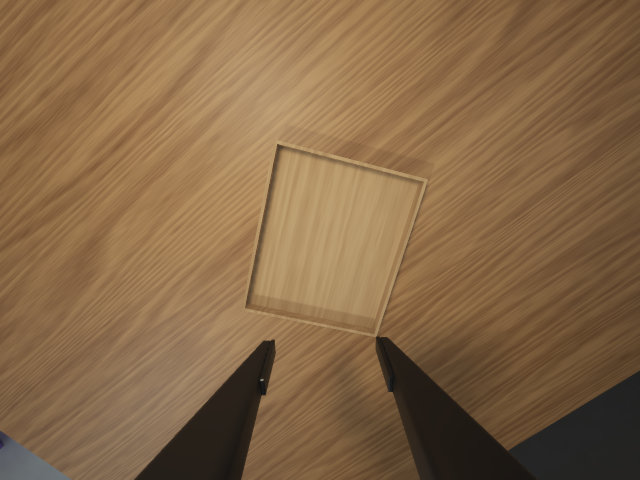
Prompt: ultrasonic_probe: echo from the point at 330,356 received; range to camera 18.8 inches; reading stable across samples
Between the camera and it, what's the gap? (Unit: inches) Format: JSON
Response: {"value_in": 18.8}

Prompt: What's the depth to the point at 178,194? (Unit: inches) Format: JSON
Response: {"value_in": 15.8}

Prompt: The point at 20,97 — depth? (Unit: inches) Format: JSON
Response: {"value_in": 14.3}

